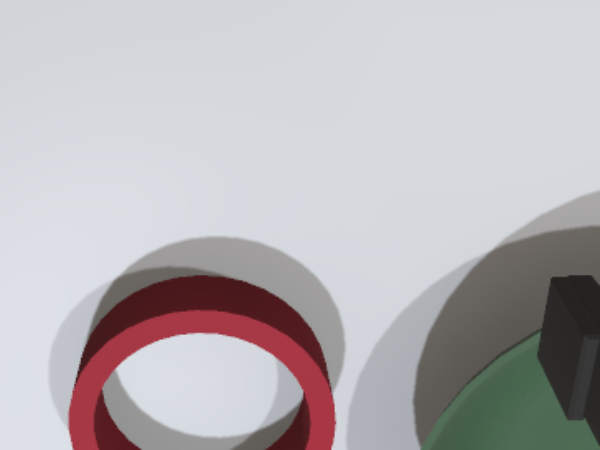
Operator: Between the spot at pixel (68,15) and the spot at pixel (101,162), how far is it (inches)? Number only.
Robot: 2
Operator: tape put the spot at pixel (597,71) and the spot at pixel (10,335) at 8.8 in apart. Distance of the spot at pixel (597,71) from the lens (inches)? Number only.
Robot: 11.7
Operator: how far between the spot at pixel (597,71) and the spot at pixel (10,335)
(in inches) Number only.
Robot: 8.8
